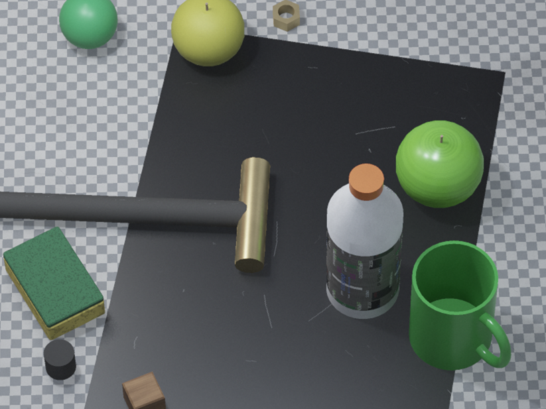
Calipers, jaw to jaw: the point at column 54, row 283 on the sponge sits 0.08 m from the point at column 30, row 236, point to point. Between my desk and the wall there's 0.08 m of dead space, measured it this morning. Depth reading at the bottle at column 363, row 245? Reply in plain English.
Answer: The depth at the bottle at column 363, row 245 is 2.62 m.
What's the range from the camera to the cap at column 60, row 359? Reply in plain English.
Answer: The depth of the cap at column 60, row 359 is 2.68 m.
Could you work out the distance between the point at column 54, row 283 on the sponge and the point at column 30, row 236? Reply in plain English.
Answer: The point at column 54, row 283 on the sponge and the point at column 30, row 236 are 0.08 m apart.
